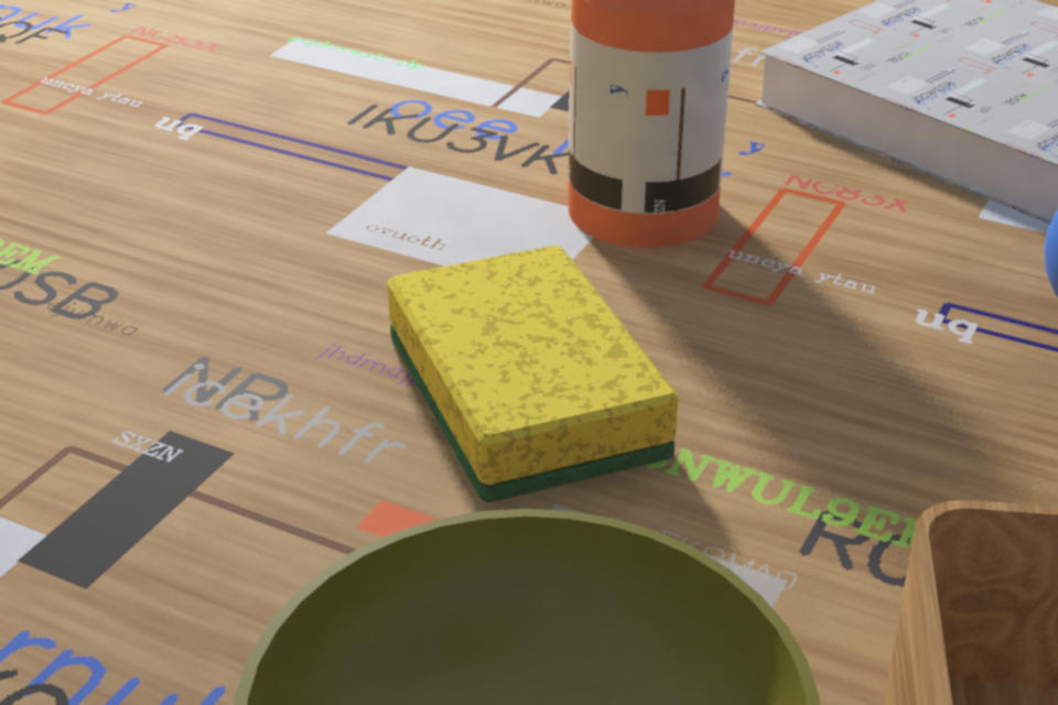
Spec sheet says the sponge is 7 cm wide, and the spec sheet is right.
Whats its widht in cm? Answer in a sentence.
That's given as 7 cm.
